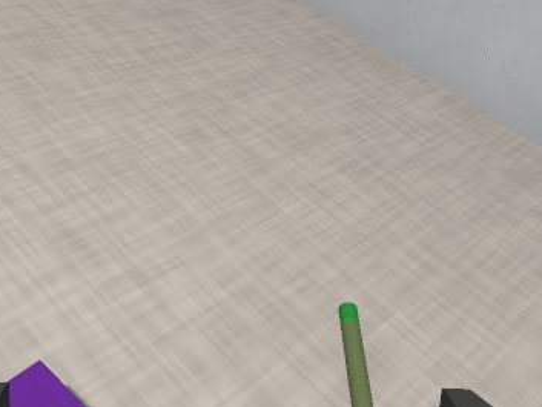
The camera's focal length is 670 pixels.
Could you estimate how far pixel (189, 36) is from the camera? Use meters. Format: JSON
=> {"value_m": 0.599}
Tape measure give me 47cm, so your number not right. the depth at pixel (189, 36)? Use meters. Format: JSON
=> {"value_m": 0.47}
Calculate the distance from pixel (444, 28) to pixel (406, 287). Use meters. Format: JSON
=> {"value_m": 0.239}
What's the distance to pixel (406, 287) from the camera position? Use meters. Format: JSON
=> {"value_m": 0.333}
